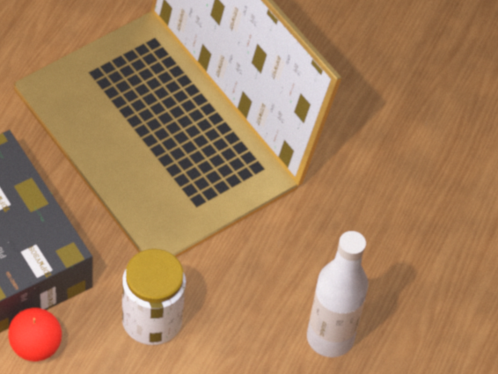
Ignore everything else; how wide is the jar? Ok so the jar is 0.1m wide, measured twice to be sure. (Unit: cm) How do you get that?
Real size ~ 10.0 cm (from the question)
Answer: 10.0 cm
